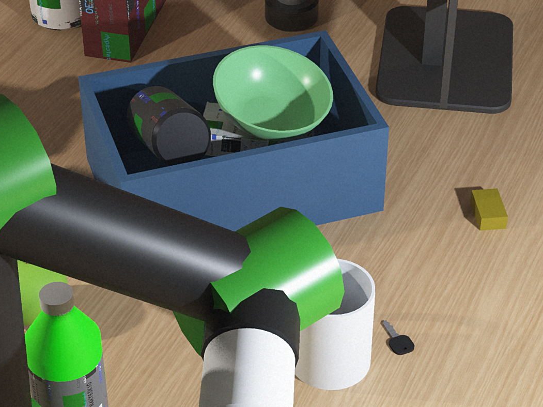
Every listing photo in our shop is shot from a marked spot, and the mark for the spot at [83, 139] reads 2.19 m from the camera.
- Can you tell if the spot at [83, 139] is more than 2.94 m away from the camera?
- no
